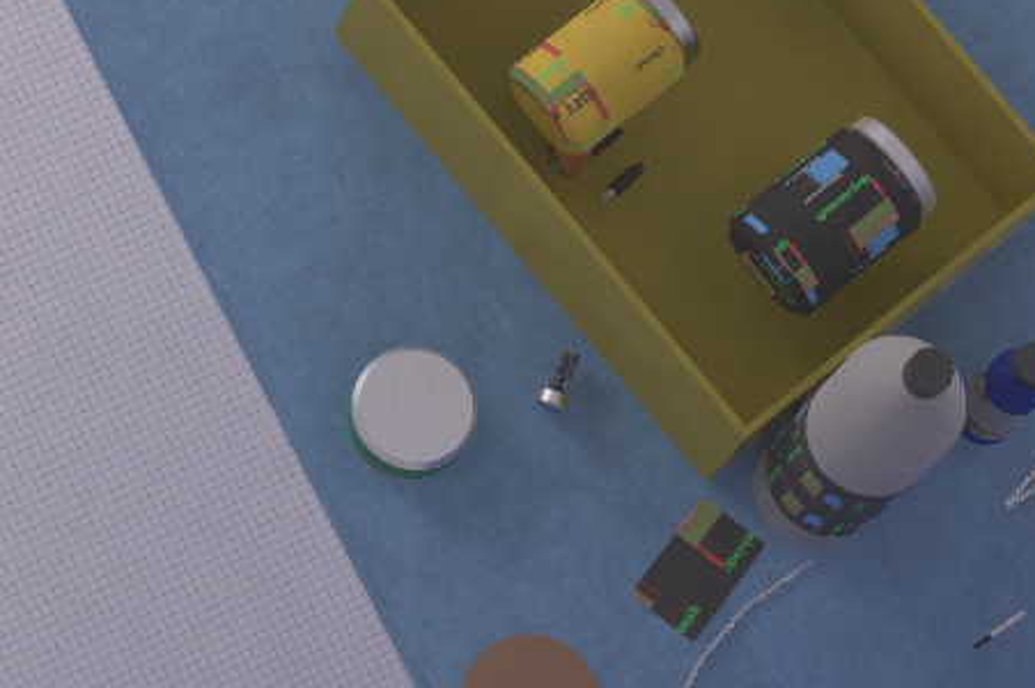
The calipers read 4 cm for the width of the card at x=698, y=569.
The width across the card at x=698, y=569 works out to 4 cm.
